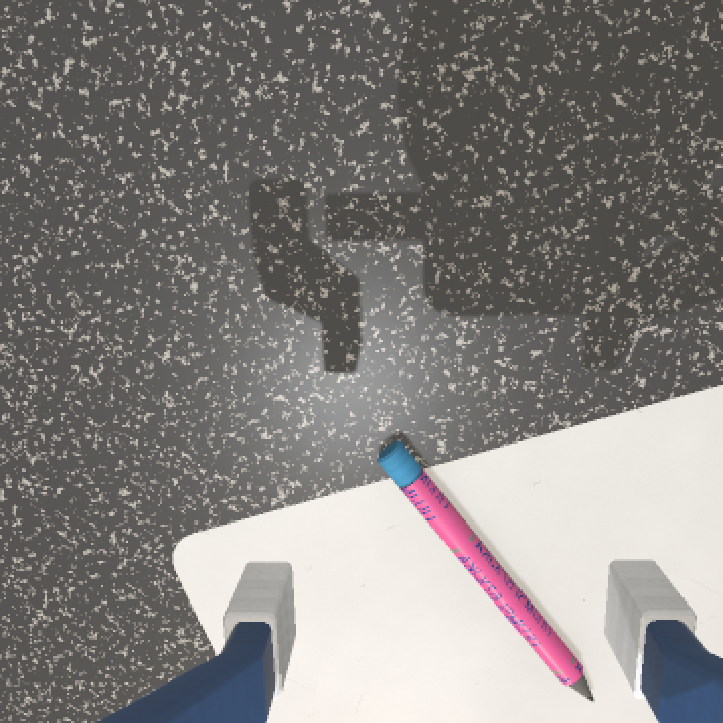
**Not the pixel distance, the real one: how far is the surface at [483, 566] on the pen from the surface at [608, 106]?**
0.151 m

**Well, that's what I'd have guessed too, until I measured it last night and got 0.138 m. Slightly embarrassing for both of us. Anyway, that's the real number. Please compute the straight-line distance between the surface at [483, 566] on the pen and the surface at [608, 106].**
0.138 m

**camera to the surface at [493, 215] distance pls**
0.186 m

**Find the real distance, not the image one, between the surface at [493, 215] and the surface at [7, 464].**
0.171 m

